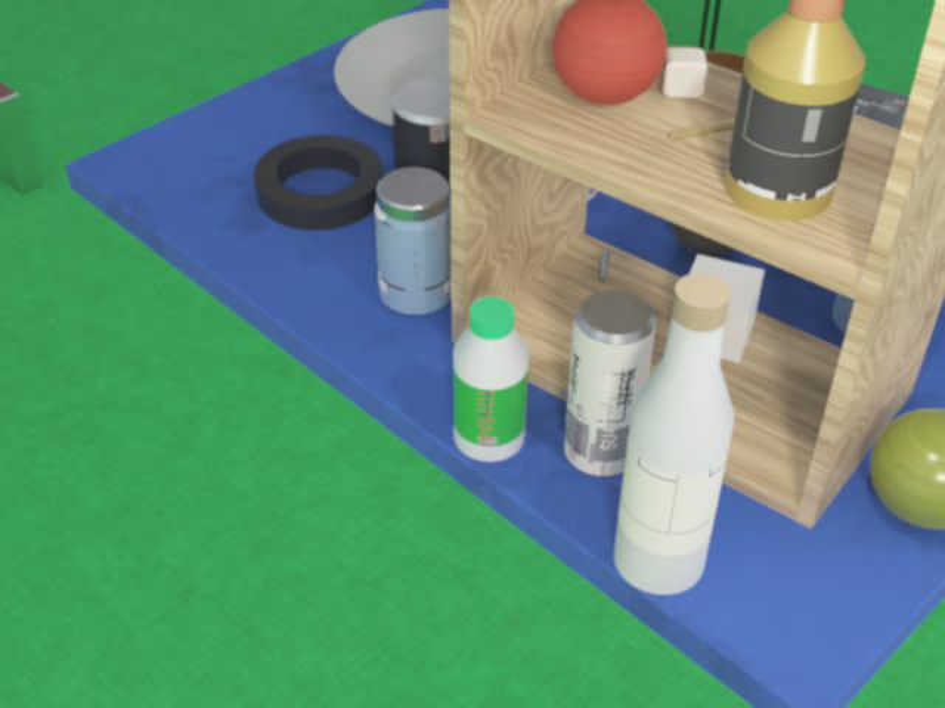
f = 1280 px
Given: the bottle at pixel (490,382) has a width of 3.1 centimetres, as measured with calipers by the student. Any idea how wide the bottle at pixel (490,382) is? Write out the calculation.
Real size = 3.1 cm (as stated)
No estimate is needed, so the answer is 3.1 cm.
